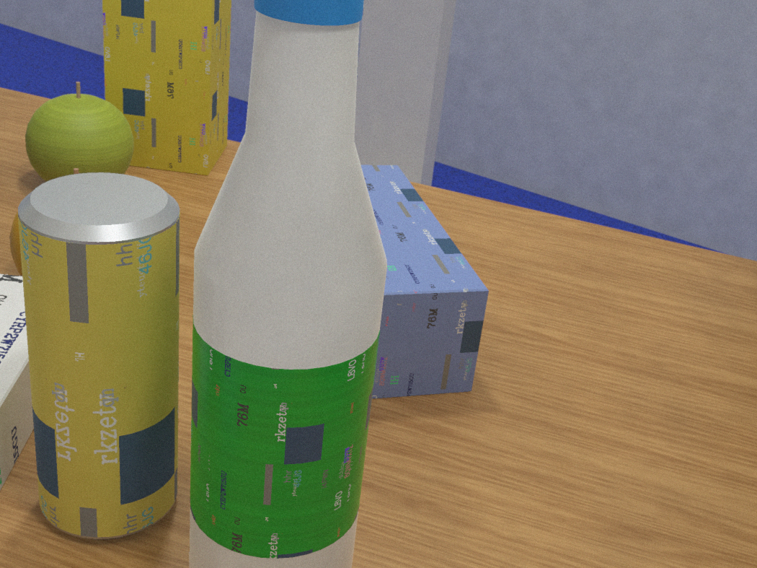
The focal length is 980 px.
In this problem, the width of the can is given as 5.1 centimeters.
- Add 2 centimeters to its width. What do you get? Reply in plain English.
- That comes to 7.1 centimeters.
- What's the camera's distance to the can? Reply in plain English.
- Relative to the camera, the can sits at a depth of 33.5 centimeters.
